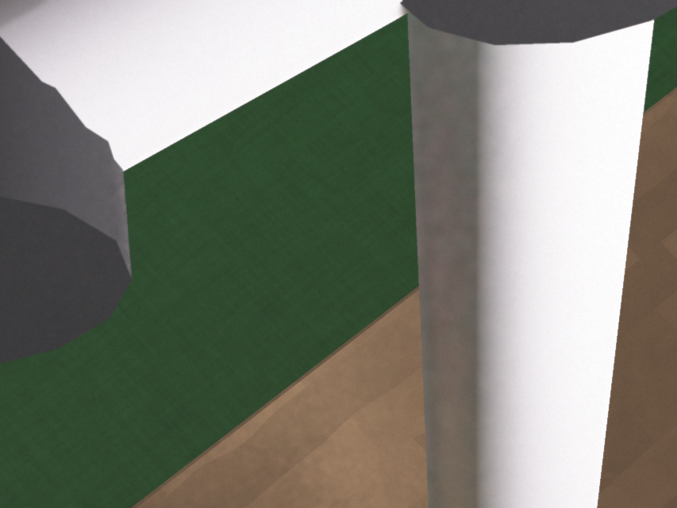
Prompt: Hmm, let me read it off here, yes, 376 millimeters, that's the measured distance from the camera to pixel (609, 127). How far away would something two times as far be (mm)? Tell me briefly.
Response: It works out to 752 millimetres.

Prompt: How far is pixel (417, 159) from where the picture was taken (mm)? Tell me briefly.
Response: It's 401 millimetres away.

